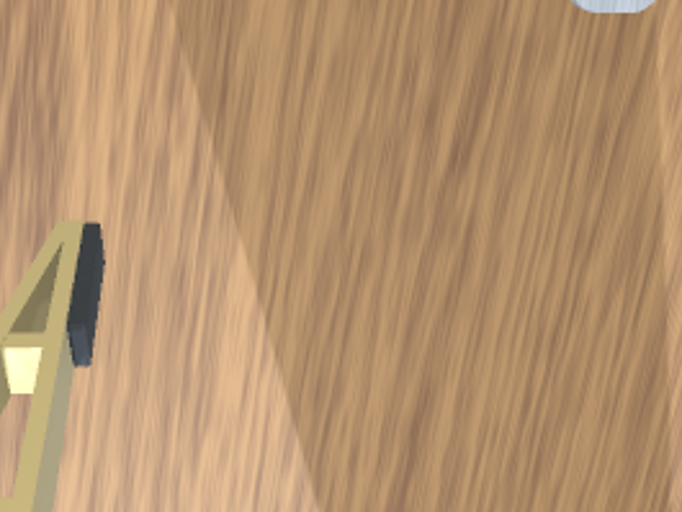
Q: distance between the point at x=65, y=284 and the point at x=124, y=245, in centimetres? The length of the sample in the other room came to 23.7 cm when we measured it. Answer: ~11.6 cm
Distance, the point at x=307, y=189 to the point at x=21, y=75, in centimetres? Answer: ~7.2 cm
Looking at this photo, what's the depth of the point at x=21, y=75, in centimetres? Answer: ~21 cm
